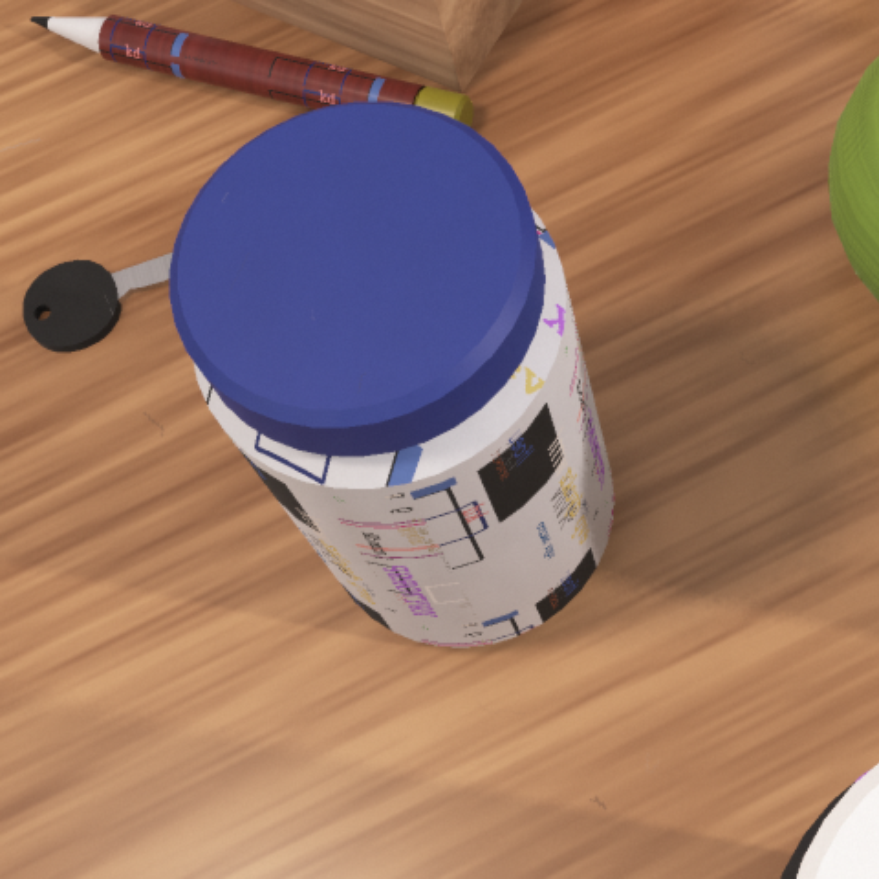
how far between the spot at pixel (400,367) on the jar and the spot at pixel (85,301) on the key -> approximately 168mm
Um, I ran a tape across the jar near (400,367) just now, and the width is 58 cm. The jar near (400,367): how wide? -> It looks closer to 58mm, so I'd double-check that 58 cm.
